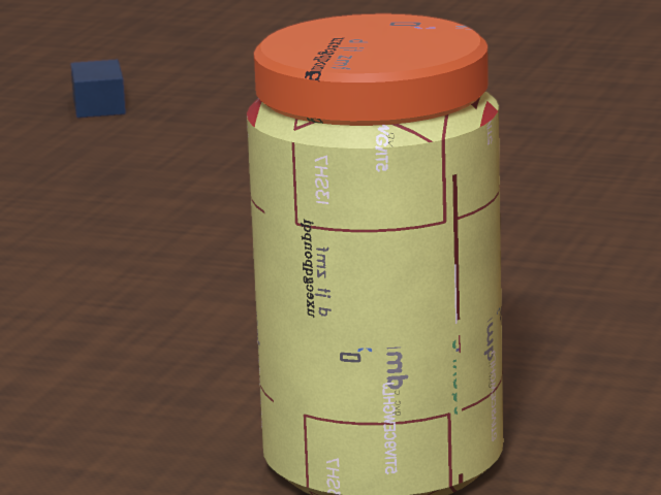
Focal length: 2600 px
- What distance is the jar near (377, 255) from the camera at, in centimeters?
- Close to 72.5 cm.
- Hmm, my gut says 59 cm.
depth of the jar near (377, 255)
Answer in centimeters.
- Somewhere near 72.5 cm.
